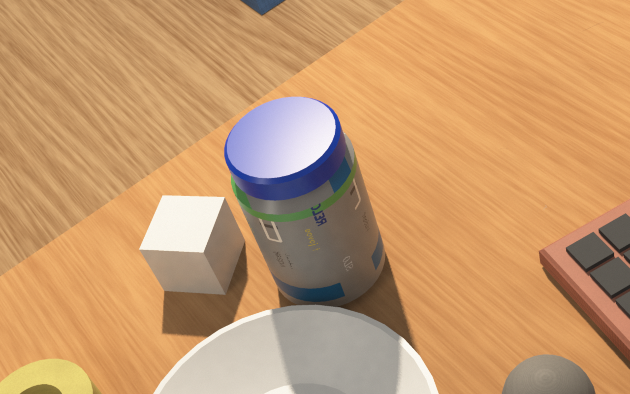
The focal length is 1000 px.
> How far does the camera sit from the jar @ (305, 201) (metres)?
about 0.452 metres
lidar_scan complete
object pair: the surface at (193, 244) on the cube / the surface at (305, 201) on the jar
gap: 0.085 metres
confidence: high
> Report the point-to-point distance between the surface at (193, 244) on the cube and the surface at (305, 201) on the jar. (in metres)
0.085 metres
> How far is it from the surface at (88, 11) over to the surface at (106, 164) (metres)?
about 0.507 metres
